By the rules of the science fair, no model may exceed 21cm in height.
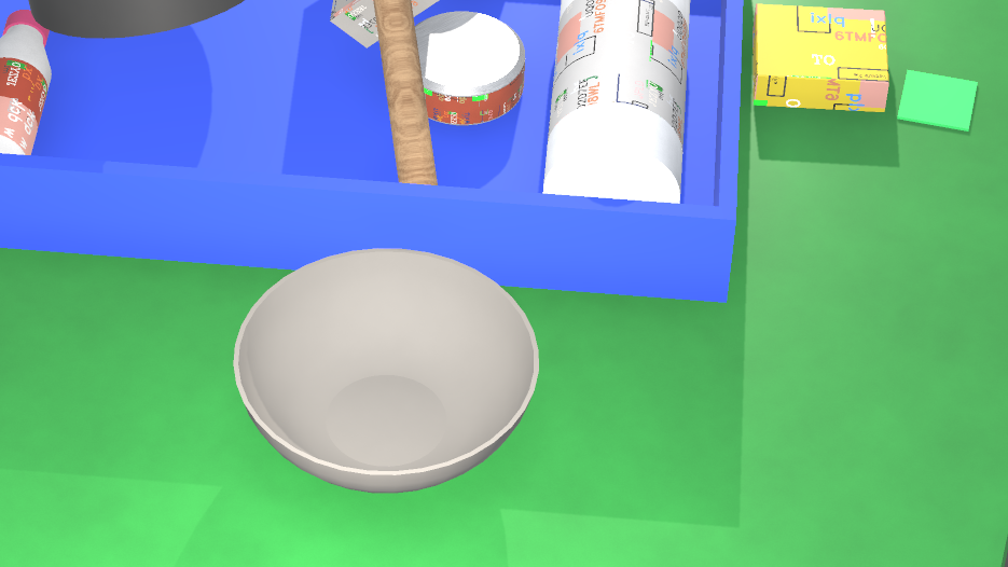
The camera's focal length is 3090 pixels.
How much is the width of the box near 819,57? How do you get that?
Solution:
Depth ≈ 210.1 cm
Edge pixels: (752, 54), (887, 61)
Size in the image = sqrt((887 - 752)^2 + (61 - 54)^2) = 135 px
Actual size = depth * size in the image / focal length = 210.1 * 135 / 3090 = 9.2 cm
